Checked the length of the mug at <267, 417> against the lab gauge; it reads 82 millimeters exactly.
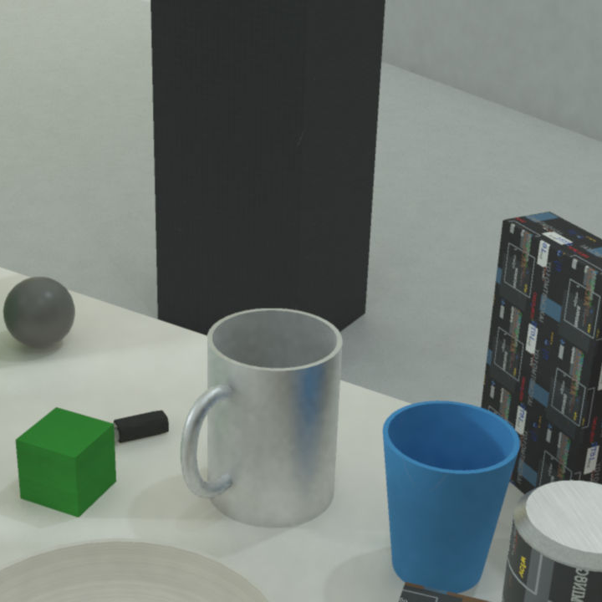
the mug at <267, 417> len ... 82 millimeters
